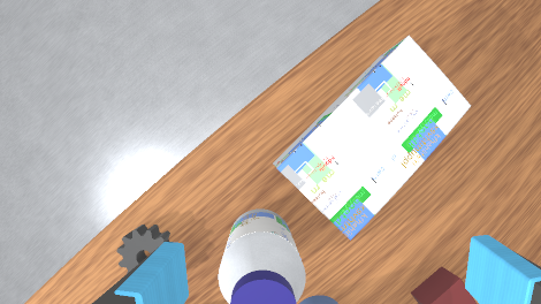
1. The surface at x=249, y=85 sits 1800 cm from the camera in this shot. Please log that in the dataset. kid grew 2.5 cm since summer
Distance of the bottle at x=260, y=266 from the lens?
17.7 cm.
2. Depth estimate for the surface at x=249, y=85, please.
It looks closer to 93.4 cm, so I'd double-check that 1800 cm.
